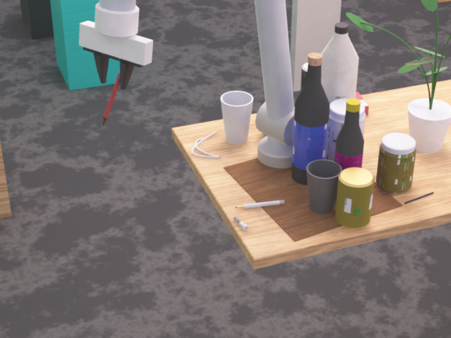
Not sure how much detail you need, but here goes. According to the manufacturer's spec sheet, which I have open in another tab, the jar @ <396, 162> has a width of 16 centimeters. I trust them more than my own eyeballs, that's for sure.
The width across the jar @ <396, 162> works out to 16 centimeters.
